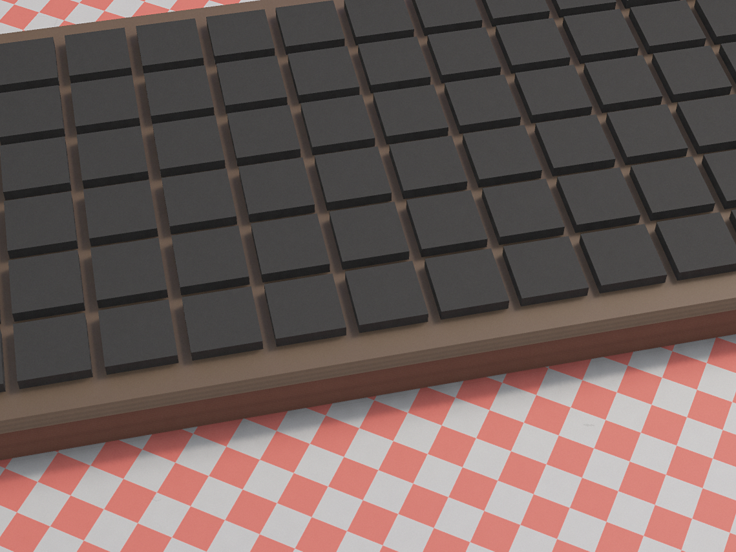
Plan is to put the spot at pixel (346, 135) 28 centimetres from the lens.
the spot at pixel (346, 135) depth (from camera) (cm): 36
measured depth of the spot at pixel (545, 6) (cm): 40
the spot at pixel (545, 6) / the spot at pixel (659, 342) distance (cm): 11
